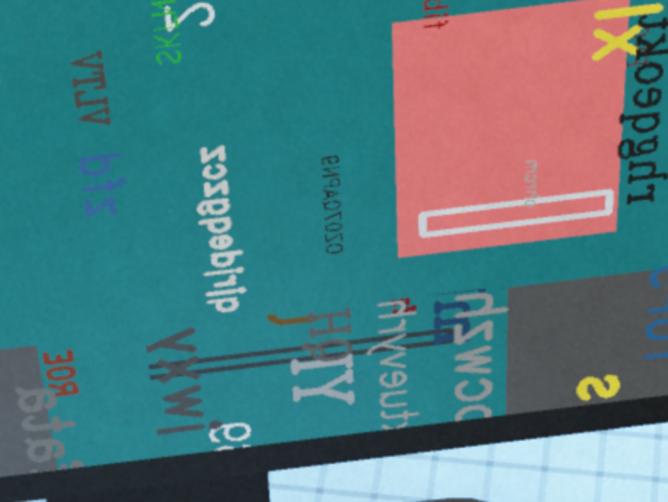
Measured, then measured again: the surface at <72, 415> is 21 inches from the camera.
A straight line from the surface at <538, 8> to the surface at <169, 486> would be 6 inches long.
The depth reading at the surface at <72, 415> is 21 inches.
